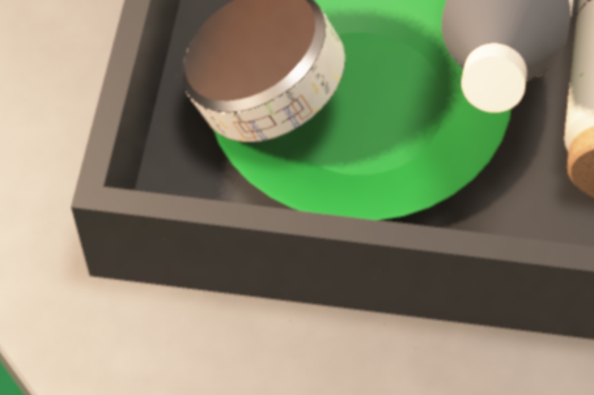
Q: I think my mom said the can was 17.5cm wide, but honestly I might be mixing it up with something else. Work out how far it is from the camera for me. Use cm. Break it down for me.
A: Physical span ≈ 8.2 cm
Edges: (200, 110), (327, 19)
Span in pixels = √((327 - 200)² + (110 - 19)²) = 156 px
Focal length ≈ 1840 px
Depth = focal length × physical span / span in pixels = 1840 × 8.2 / 156 = 96.7 cm
